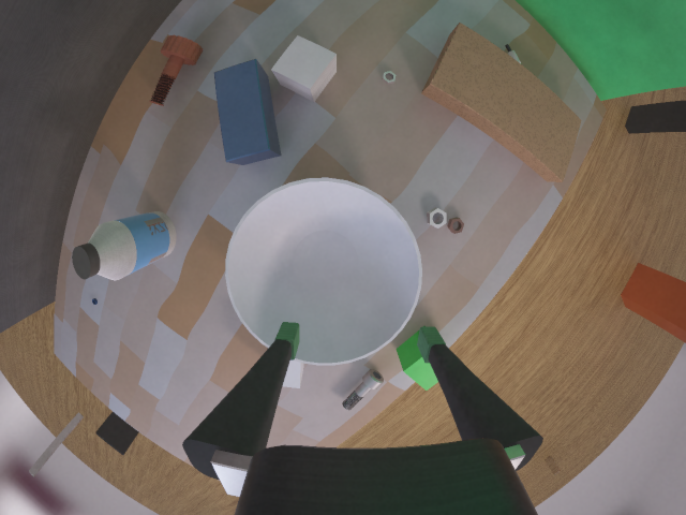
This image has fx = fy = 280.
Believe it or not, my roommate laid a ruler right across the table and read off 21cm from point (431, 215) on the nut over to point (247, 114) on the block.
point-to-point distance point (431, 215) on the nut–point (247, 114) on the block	21cm
